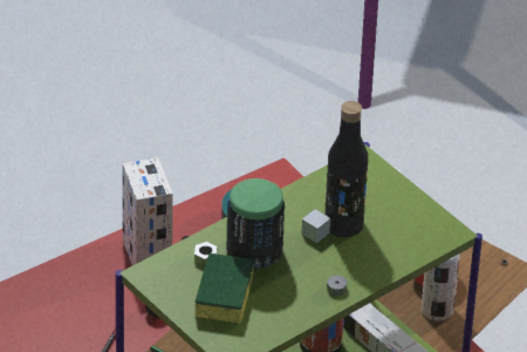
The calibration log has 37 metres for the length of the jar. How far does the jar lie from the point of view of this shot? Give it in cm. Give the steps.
37 metres can't be right, so I'll go by the picture.
Actual size ≈ 11.8 cm
Edges: (254, 258), (257, 178)
Apparent size = sqrt((257 - 254)^2 + (258 - 178)^2) = 80 px
Focal length ≈ 2980 px
Distance from the camera = focal length * actual size / apparent size = 2980 * 11.8 / 80 = 439.6 cm
